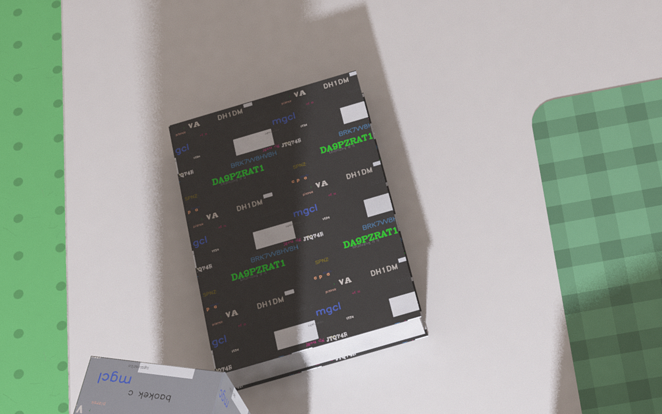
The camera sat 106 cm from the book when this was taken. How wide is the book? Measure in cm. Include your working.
Distance = 106.0 cm, as given
Opposite edges: (193, 257), (393, 204)
Size in pixels = sqrt((393 - 193)^2 + (257 - 204)^2) = 207 px
Focal length ≈ 1780 px
Actual size = distance * size in pixels / focal length = 106.0 * 207 / 1780 = 12.3 cm
